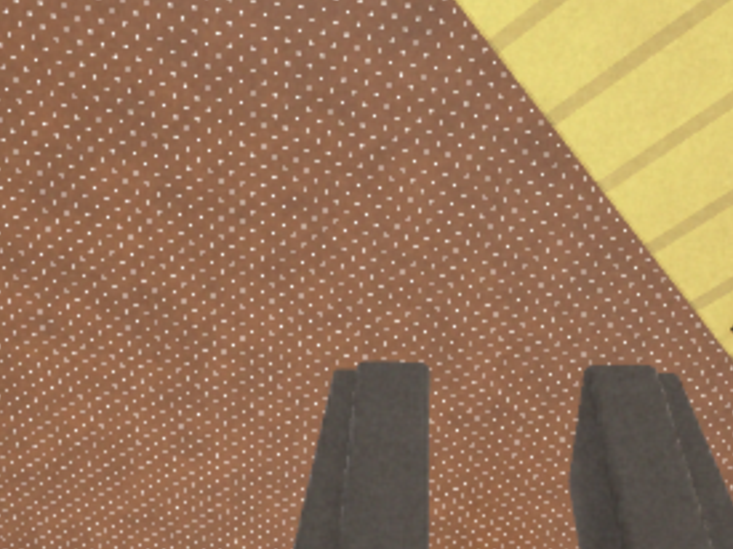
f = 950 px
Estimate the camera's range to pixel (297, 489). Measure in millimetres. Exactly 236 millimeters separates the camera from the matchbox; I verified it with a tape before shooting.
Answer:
1531
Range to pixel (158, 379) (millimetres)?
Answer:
1430
